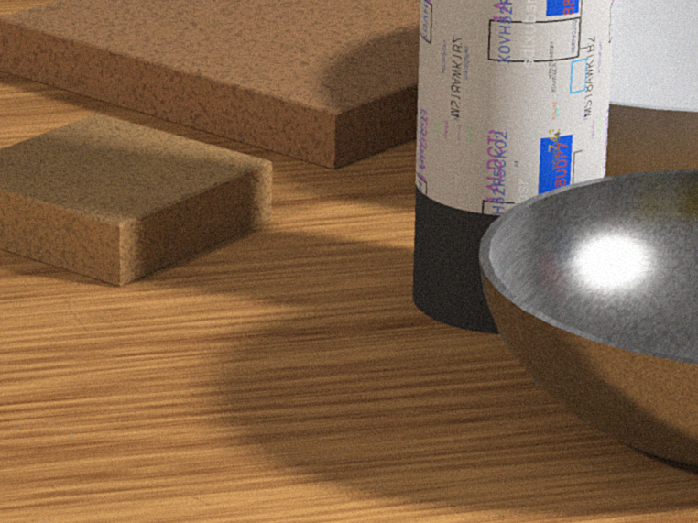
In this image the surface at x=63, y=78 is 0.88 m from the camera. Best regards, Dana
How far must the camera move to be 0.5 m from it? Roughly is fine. 0.38 m
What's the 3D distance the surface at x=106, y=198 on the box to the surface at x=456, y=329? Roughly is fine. 0.1 m
